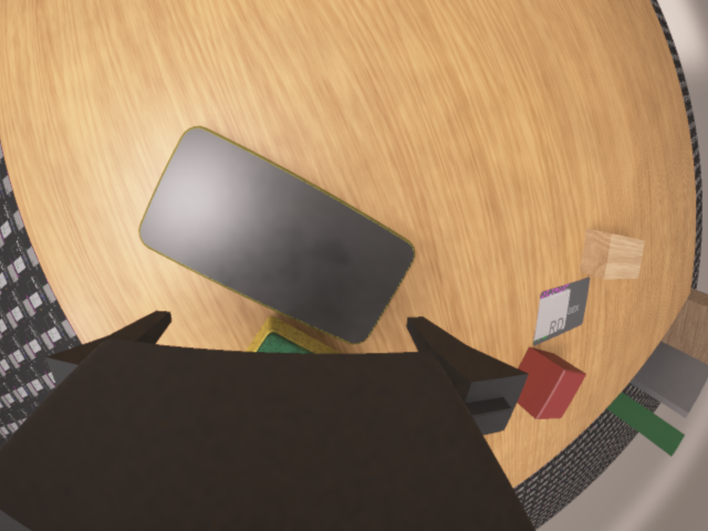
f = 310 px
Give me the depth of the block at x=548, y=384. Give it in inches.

8.7 in from the camera.

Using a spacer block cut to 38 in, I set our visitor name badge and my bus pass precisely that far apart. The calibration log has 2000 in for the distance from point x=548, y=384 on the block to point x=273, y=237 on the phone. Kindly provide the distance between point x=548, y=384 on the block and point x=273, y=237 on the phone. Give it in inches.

It looks closer to 9.8 in, so I'd double-check that 2000 in.

